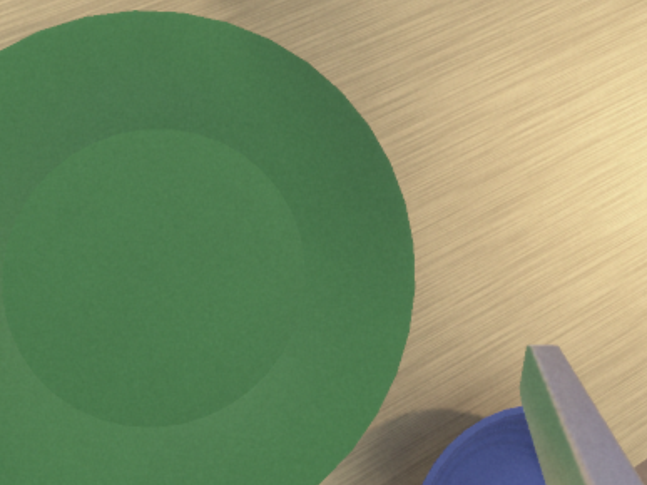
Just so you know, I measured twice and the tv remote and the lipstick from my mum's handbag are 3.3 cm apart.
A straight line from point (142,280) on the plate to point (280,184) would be 6.8 cm long.
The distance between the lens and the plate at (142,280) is 30.8 cm.
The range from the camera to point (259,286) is 32.1 cm.
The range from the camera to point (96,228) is 30.2 cm.
